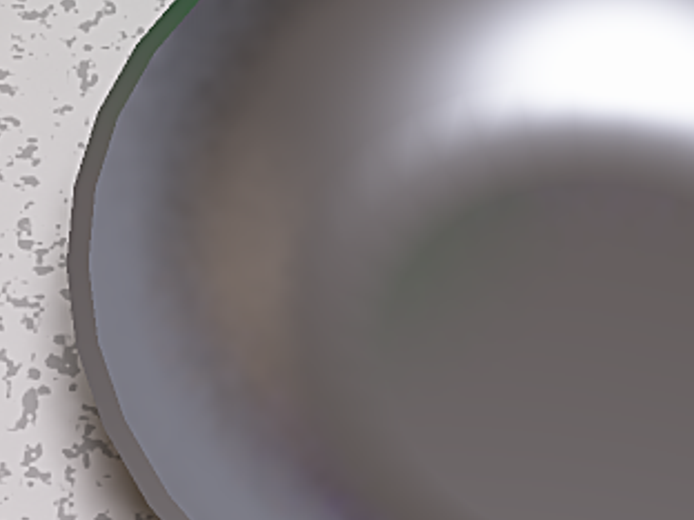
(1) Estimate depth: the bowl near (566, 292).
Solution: Approximately 453 mm
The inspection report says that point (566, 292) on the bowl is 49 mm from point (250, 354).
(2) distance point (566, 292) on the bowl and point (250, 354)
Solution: 49 mm
